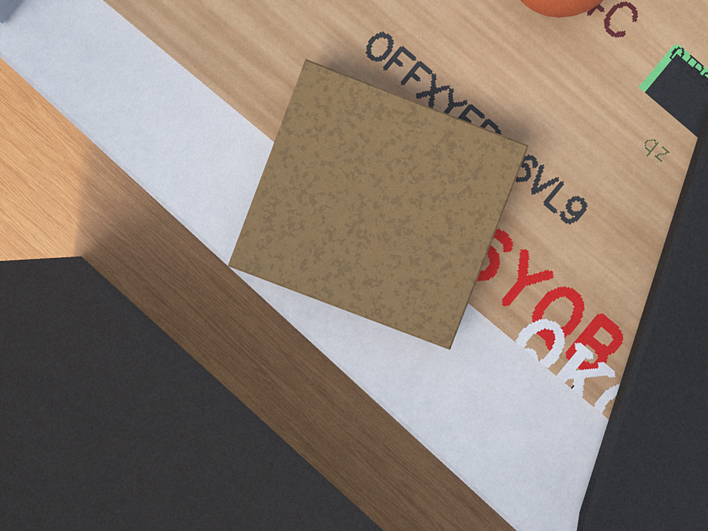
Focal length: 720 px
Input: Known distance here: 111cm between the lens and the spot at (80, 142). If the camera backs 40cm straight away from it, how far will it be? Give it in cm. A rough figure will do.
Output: 151
